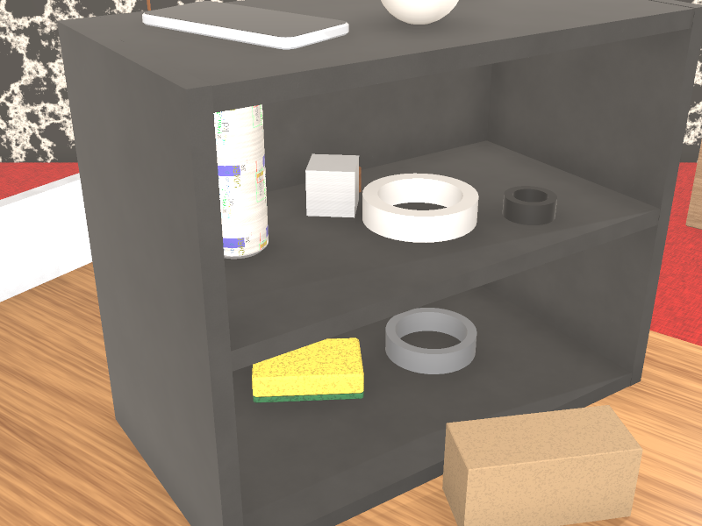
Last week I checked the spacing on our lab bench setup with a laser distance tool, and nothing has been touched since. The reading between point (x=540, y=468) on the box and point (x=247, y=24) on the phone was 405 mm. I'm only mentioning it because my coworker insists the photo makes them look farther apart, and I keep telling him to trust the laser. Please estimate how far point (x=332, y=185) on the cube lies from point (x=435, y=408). About 237 mm.
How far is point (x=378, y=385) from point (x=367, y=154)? About 235 mm.
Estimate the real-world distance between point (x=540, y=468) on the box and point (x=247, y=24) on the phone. 405 mm.
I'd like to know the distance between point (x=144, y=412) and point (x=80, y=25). About 322 mm.
